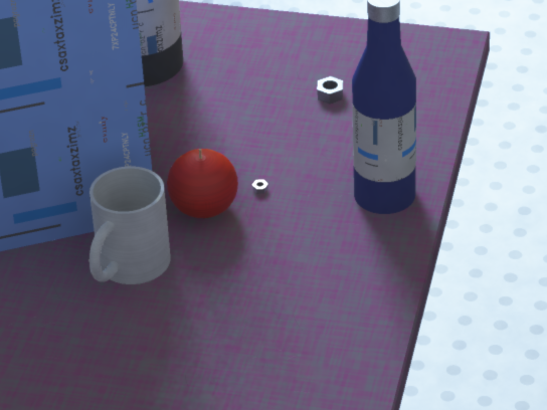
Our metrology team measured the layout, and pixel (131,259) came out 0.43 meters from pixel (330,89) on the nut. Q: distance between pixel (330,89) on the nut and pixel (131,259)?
0.43 meters
